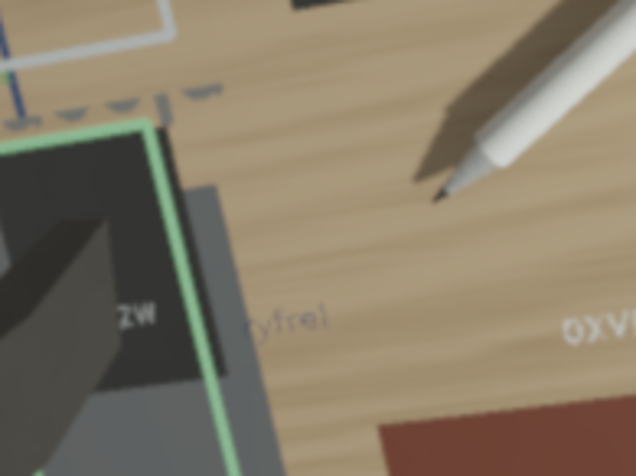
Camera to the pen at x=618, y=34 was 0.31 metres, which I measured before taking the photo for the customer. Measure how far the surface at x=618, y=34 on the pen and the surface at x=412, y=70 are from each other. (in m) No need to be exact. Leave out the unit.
0.06
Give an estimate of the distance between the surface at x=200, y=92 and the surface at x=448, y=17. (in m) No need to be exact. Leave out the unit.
0.08
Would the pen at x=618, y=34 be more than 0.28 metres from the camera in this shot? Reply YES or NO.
YES
